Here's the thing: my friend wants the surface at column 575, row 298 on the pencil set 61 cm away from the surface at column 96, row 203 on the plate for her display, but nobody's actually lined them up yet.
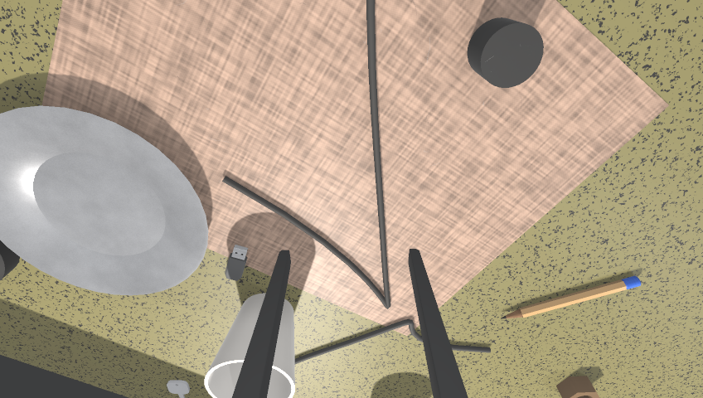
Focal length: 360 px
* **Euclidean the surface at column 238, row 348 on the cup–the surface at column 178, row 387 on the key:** 22 cm
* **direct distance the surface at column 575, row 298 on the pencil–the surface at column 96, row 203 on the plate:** 45 cm
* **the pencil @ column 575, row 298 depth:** 36 cm
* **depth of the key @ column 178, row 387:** 45 cm
